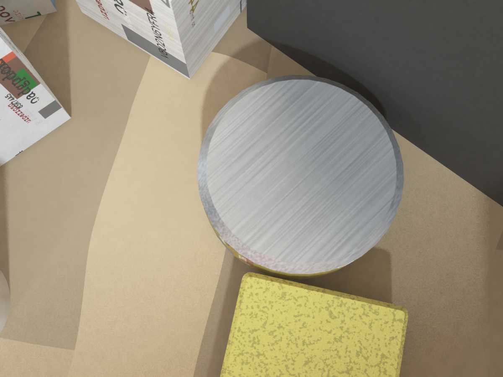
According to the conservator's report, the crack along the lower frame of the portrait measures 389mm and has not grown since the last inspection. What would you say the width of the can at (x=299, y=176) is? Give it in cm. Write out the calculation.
Distance ≈ 22.2 cm
Edge pixels: (210, 223), (389, 126)
Apparent span = √((389 − 210)² + (223 − 126)²) = 204 px
Focal length ≈ 540 px
Physical span = distance × apparent span ÷ focal length = 22.2 × 204 ÷ 540 = 8.4 cm
